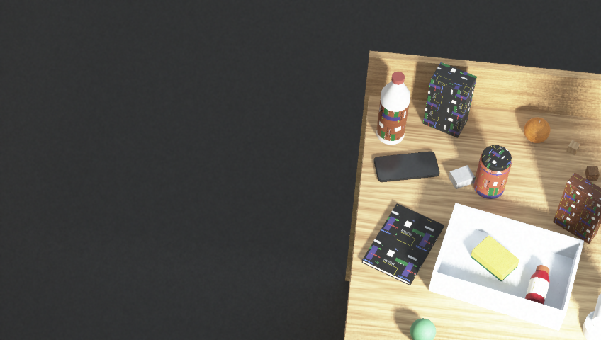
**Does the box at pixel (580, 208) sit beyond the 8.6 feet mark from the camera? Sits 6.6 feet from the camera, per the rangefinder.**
no

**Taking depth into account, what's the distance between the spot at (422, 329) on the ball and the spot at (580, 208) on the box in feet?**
1.1 feet

